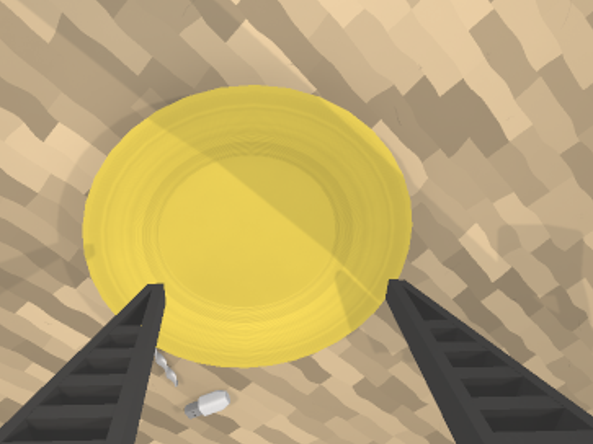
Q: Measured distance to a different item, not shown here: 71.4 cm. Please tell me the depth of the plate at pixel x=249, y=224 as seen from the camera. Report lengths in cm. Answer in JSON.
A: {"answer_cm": 23.3}
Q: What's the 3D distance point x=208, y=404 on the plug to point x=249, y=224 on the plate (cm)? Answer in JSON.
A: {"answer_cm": 14.6}
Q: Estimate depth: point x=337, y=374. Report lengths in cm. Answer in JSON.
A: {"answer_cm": 31.1}
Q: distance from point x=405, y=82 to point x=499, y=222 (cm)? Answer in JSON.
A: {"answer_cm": 11}
